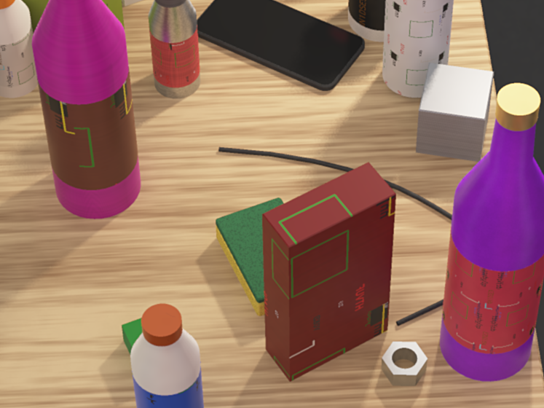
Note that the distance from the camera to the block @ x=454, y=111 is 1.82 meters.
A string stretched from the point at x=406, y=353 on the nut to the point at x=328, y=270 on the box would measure 0.15 meters.
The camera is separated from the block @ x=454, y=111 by 1.82 meters.
